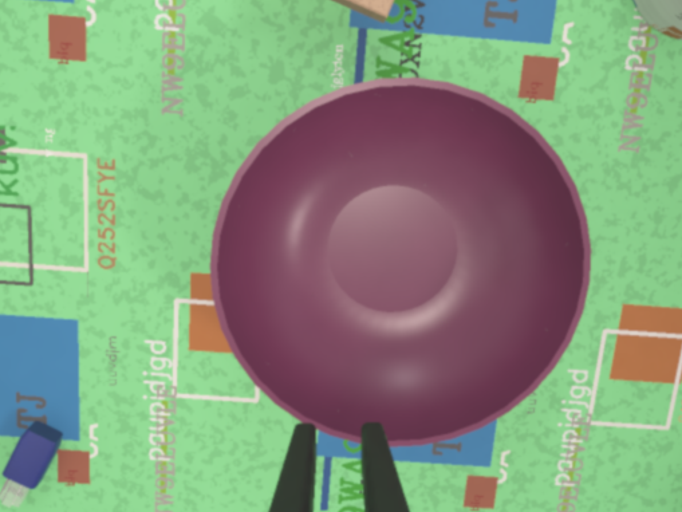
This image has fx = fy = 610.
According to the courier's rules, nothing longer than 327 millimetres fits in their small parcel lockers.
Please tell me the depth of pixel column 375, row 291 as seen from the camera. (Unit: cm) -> 30.1
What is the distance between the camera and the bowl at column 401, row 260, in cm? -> 29.7
